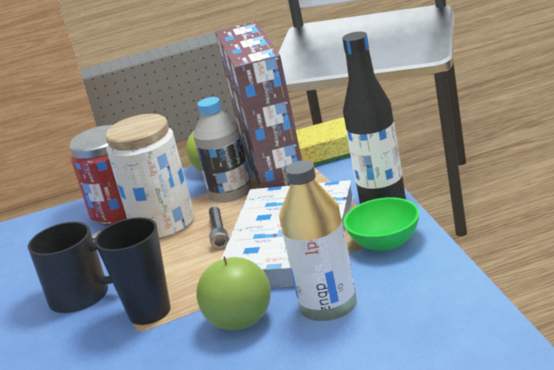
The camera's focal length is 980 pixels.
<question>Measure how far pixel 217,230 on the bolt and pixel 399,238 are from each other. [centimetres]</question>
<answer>24.2 centimetres</answer>
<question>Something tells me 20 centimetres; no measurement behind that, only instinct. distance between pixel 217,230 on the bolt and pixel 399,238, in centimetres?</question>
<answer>24.2 centimetres</answer>
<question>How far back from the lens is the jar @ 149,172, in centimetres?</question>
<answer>126.1 centimetres</answer>
